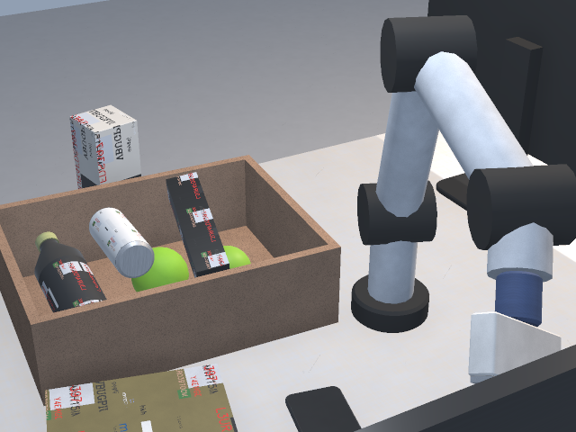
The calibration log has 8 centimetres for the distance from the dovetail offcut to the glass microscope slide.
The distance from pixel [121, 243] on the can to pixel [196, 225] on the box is 11 centimetres.
